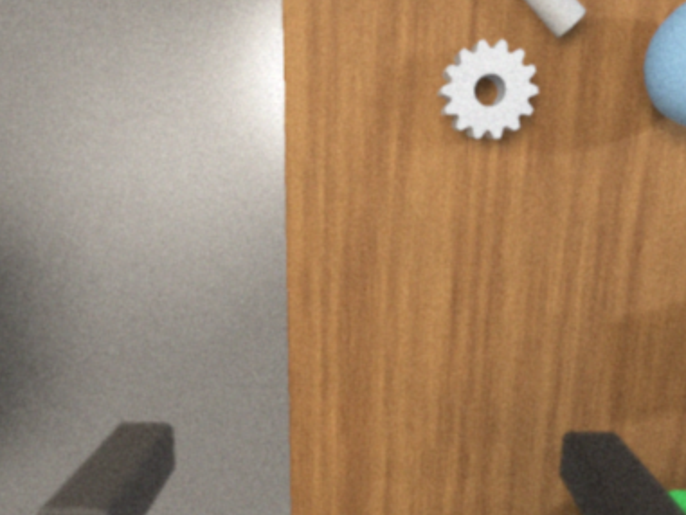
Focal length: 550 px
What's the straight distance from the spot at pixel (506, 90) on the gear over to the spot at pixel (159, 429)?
0.26 meters

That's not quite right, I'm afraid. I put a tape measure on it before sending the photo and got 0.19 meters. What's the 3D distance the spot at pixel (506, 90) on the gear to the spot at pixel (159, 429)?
0.19 meters

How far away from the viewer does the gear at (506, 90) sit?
0.213 meters

